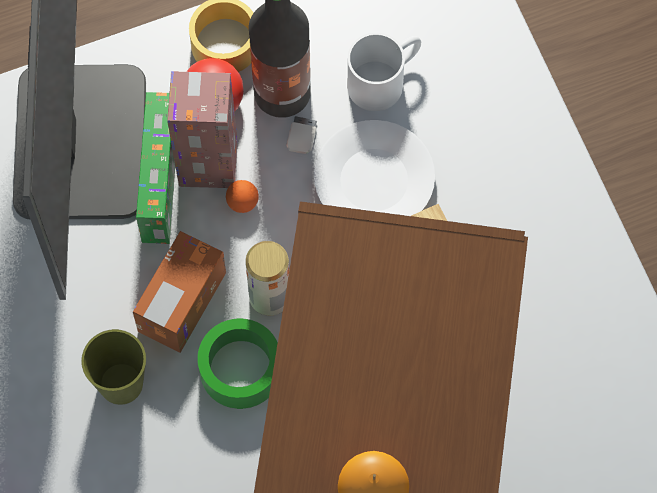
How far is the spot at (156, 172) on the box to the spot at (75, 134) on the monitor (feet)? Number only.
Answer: 0.5
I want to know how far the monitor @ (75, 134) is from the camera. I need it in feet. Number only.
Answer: 8.9
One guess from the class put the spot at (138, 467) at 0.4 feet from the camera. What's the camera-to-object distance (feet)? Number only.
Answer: 8.4
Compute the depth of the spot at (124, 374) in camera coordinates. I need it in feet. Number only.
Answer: 8.6
